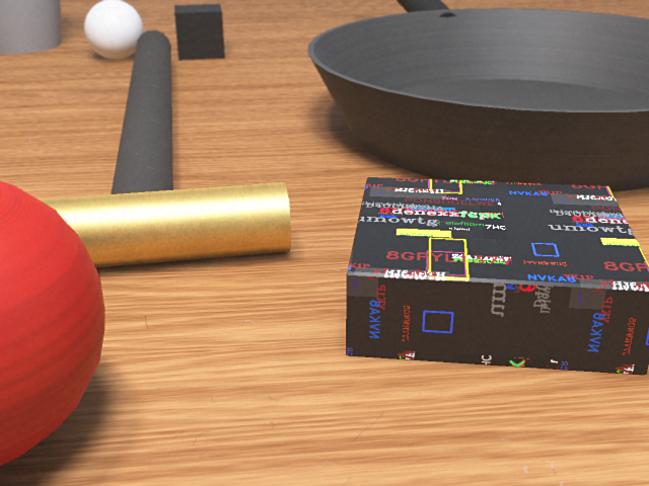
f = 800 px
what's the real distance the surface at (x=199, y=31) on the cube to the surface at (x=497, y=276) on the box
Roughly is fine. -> 42 cm
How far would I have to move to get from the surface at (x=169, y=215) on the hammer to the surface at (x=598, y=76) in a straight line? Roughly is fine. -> 33 cm
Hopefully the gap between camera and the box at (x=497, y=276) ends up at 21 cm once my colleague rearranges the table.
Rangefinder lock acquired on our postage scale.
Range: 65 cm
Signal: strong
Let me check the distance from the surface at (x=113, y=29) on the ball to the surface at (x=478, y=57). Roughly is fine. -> 26 cm
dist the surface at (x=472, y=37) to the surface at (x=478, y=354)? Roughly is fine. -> 34 cm
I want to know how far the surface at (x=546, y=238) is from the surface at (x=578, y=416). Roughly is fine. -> 6 cm
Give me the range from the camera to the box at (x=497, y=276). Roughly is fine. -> 23 cm
